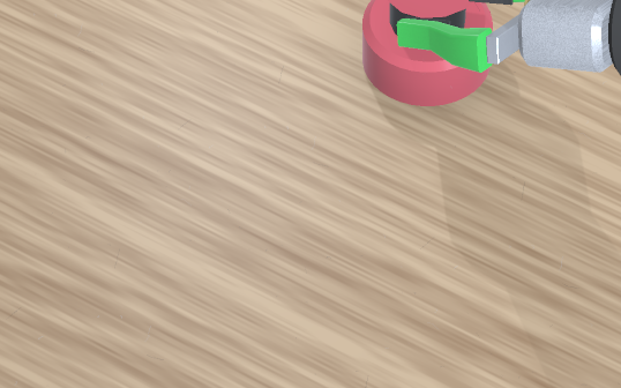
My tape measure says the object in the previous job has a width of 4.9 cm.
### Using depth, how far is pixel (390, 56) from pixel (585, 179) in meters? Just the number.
0.12

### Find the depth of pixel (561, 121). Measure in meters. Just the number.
1.8

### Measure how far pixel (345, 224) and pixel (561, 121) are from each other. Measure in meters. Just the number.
0.14

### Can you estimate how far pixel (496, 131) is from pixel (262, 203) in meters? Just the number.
0.13

